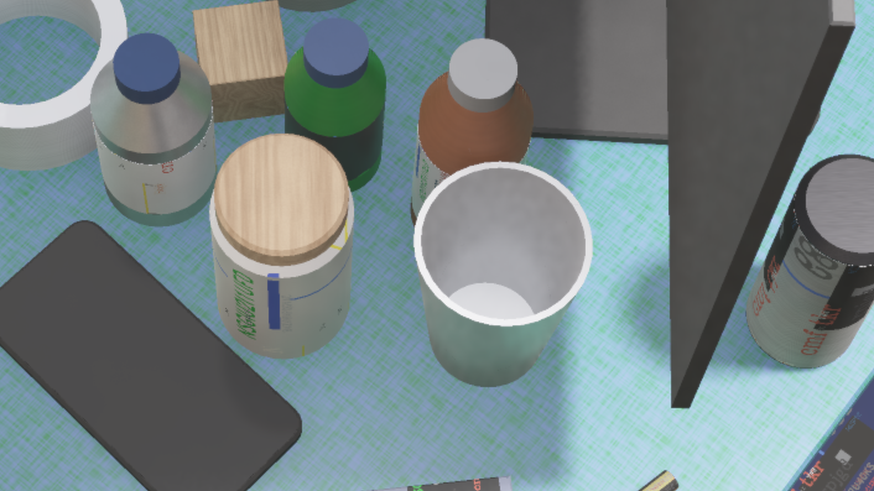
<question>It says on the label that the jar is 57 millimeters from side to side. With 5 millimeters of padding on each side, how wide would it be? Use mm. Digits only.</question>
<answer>67</answer>
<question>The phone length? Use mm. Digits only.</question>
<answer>144</answer>
